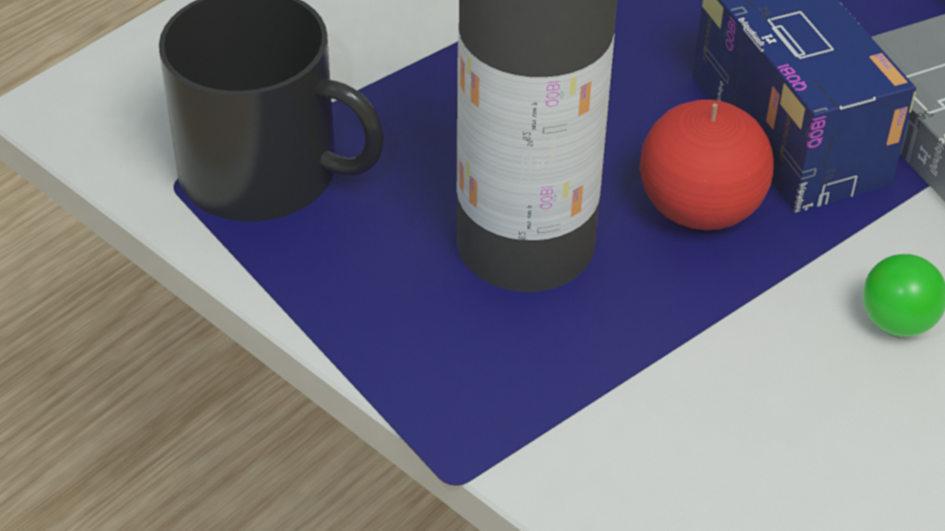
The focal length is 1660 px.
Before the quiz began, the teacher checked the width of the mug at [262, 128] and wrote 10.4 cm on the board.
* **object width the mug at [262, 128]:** 10.4 cm
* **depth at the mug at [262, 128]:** 90.2 cm
